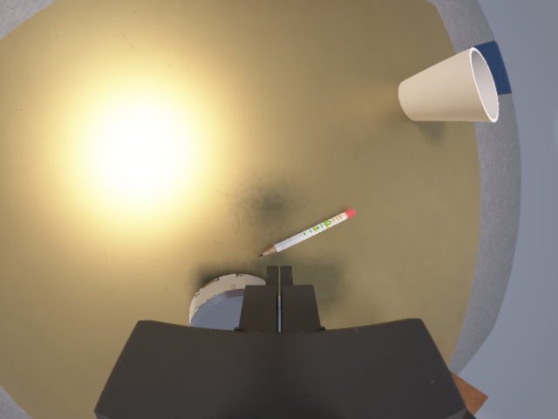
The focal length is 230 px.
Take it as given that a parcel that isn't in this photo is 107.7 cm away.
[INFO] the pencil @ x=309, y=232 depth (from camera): 19.5 cm.
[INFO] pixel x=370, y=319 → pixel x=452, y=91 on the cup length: 27.7 cm.
